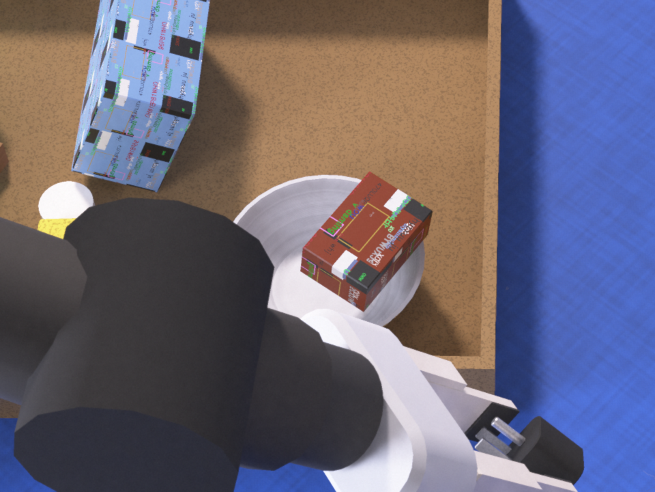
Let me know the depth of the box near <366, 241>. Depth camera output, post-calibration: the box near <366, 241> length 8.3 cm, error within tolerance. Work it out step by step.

True size ≈ 8.3 cm (your figure)
Opposite edges: (326, 288), (404, 193)
Size in pixels = √((404 − 326)² + (288 − 193)²) = 123 px
Focal length ≈ 1950 px
Depth = focal length × true size ÷ size in pixels = 1950 × 8.3 ÷ 123 = 131.6 cm
